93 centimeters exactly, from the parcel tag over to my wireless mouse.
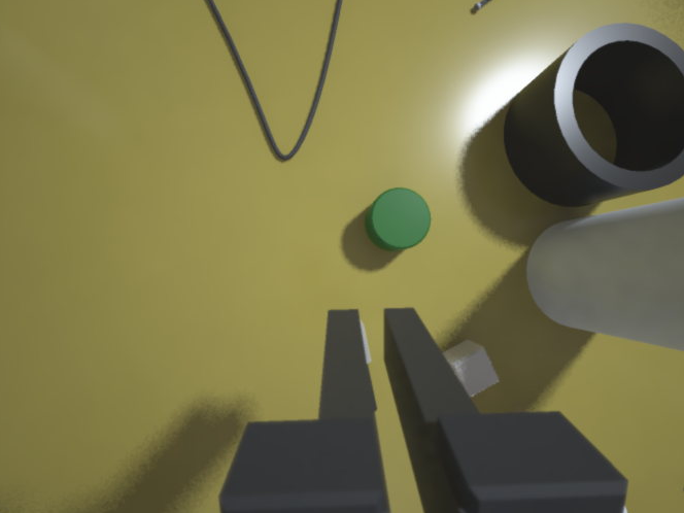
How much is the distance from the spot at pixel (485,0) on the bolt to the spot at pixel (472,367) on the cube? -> 24.6 centimeters
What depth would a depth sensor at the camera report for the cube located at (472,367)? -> 18.9 centimeters
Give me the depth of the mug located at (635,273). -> 14.4 centimeters
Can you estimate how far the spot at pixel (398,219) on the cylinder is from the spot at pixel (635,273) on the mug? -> 11.3 centimeters
